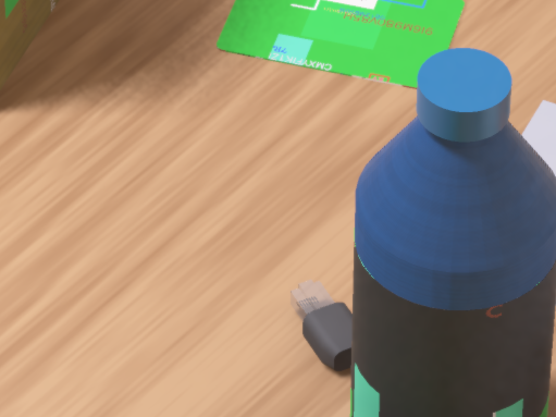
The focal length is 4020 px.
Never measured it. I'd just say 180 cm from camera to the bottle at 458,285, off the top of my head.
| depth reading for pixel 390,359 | 133 cm |
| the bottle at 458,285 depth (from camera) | 129 cm |
